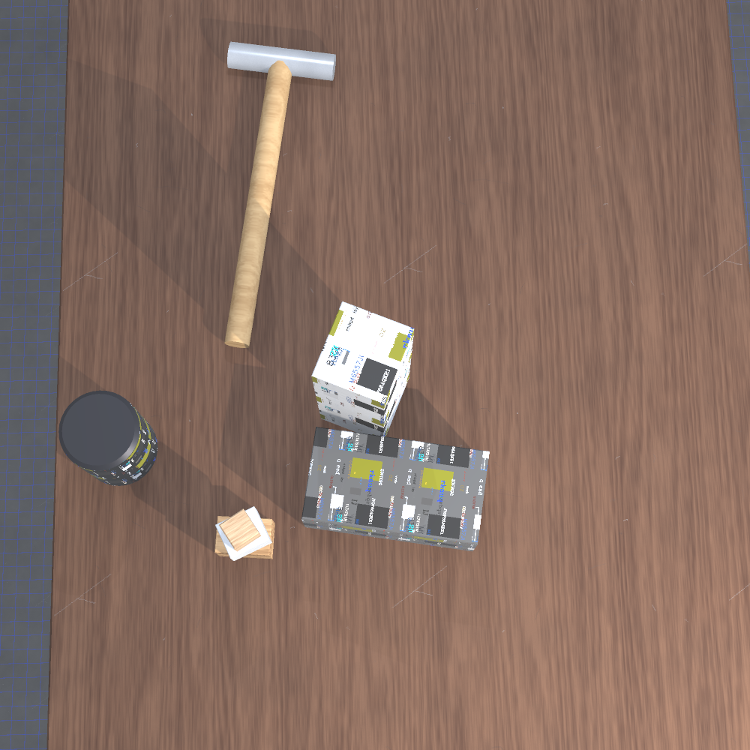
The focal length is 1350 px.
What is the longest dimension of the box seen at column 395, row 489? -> about 0.16 m
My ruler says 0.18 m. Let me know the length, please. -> 0.18 m
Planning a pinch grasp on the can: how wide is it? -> about 0.08 m
